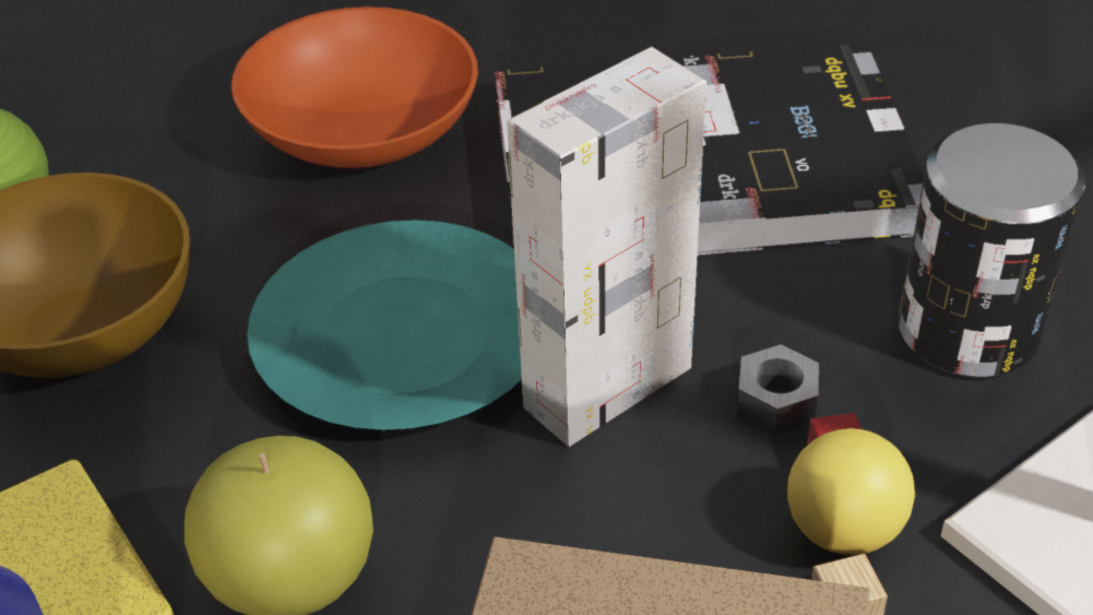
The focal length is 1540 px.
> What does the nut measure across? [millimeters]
38
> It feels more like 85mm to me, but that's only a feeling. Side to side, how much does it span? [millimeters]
38
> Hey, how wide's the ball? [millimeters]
55
